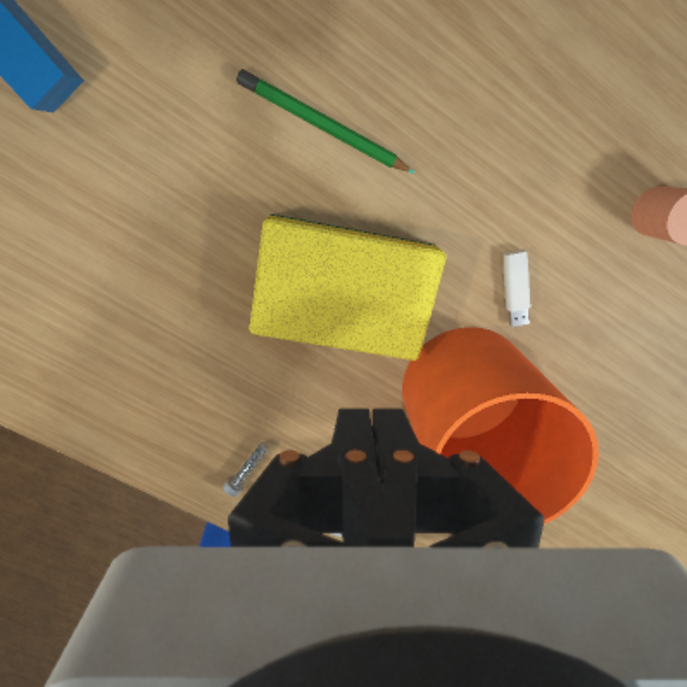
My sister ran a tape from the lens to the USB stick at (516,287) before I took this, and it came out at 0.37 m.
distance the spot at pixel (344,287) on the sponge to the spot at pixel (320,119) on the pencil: 0.11 m
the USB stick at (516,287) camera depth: 0.37 m
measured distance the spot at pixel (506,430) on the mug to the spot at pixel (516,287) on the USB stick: 0.12 m
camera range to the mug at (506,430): 0.406 m
